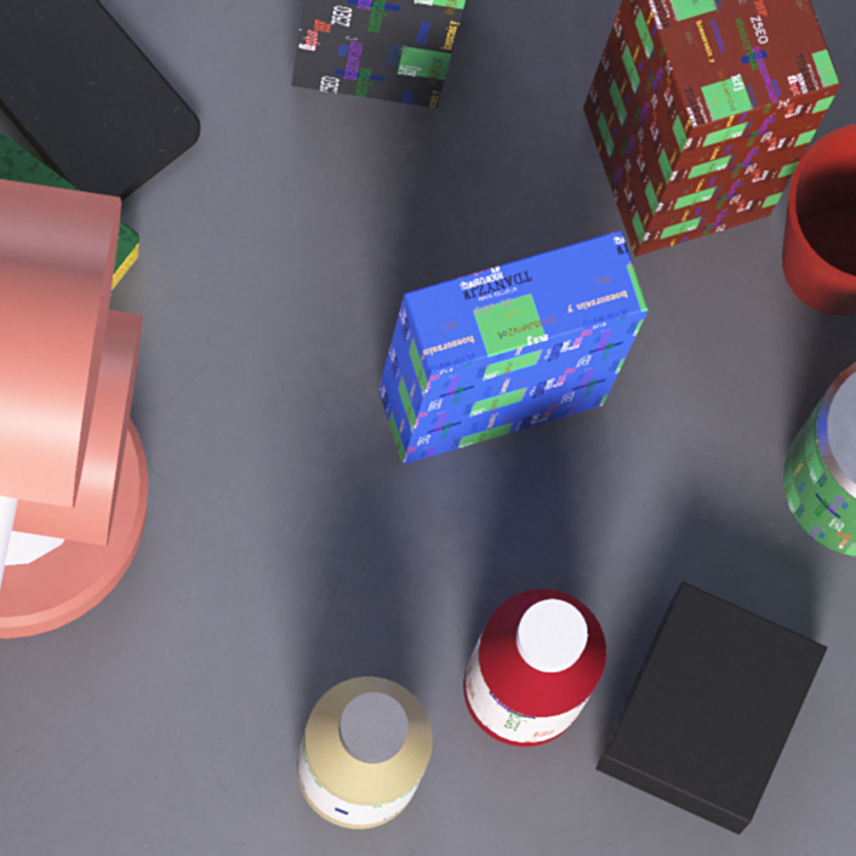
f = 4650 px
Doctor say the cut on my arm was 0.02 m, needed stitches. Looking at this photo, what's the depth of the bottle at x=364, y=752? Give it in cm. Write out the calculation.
Actual size ≈ 5.6 cm
Opposite edges: (305, 729), (421, 776)
Size in pixels = √((421 - 305)² + (776 - 729)²) = 125 px
Distance = focal length · actual size / size in pixels = 4650 · 5.6 / 125 = 208.3 cm
